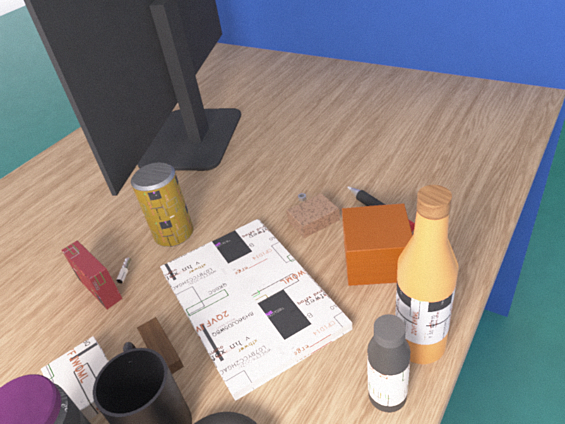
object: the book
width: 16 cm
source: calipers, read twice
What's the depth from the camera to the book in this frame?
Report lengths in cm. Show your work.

Real size ≈ 16.0 cm (your figure)
Opposite edges: (198, 333), (306, 272)
Size in the image = √((306 − 198)² + (333 − 272)²) = 124 px
Focal length ≈ 490 px
Distance = focal length × real size ÷ size in the image = 490 × 16.0 ÷ 124 = 63.2 cm
